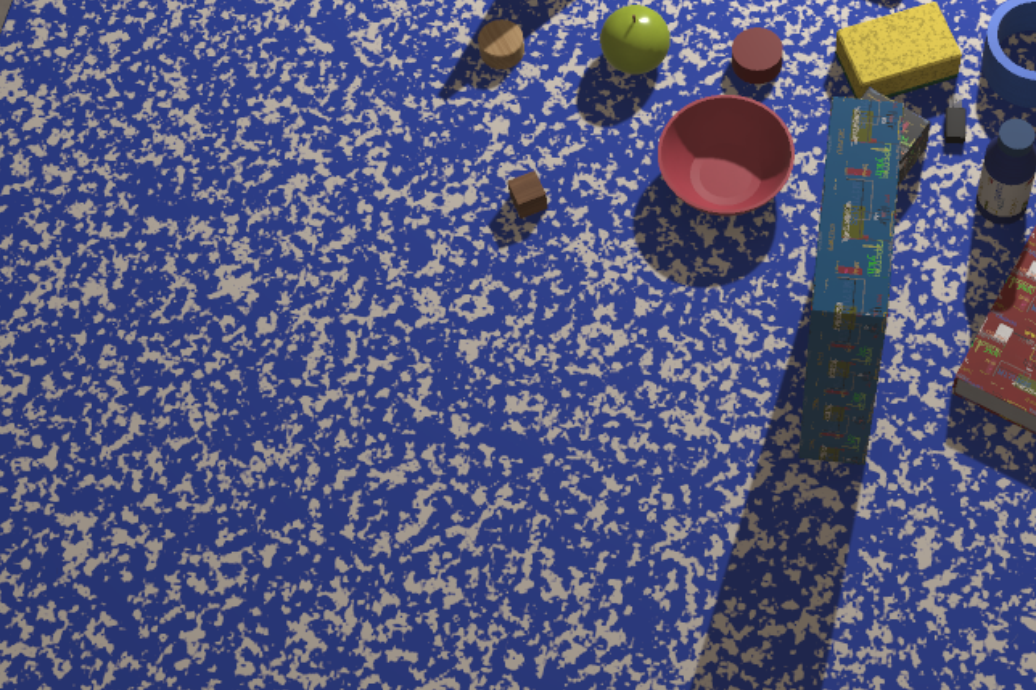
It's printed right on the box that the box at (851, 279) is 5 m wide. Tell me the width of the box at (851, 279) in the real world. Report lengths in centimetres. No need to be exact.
About 5 cm, going by the photo. Is 5 m a typo?

